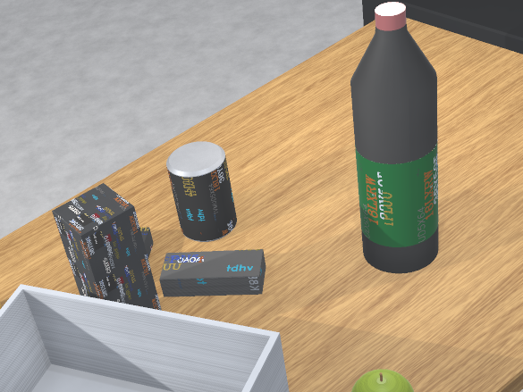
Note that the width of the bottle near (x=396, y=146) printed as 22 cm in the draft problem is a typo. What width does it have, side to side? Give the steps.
Depth ≈ 101.6 cm
Opposite edges: (355, 138), (436, 136)
Size in the image = √((436 - 355)² + (138 - 136)²) = 81 px
Focal length ≈ 950 px
Physical size = depth · size in the image / focal length = 101.6 · 81 / 950 = 8.7 cm
